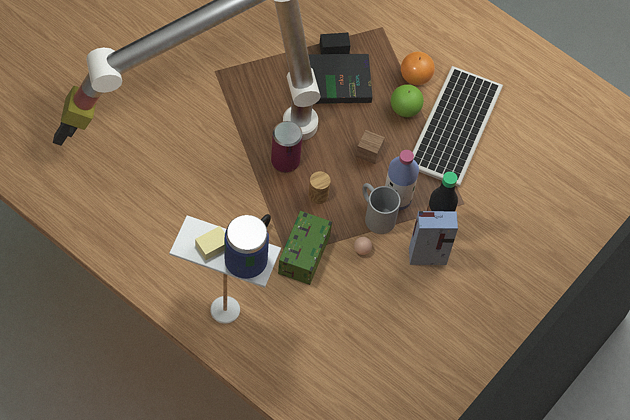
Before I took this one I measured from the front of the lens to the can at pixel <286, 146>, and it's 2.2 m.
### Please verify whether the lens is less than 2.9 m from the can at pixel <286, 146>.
yes

